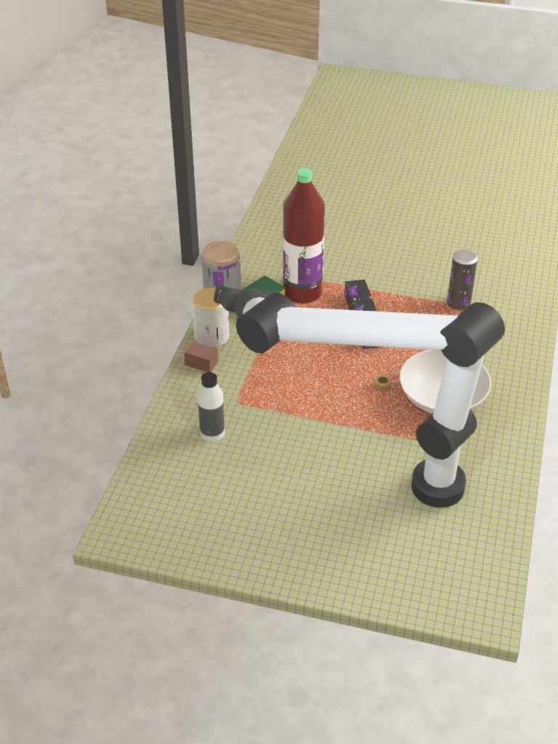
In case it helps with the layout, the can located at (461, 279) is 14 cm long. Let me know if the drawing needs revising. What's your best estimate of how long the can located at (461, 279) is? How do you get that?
Actual span = 14.0 cm (from the question)
Answer: 14.0 cm
